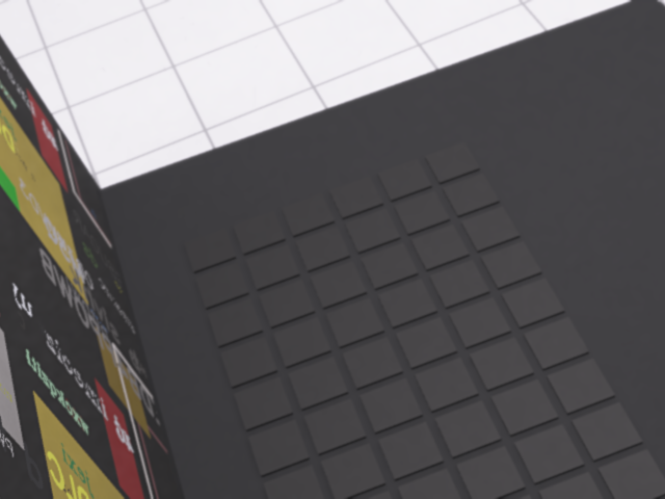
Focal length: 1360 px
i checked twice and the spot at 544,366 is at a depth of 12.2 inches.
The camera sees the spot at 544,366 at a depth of 12.2 inches.
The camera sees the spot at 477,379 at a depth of 12.3 inches.
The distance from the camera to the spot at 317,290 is 13.4 inches.
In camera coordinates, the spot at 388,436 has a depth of 12 inches.
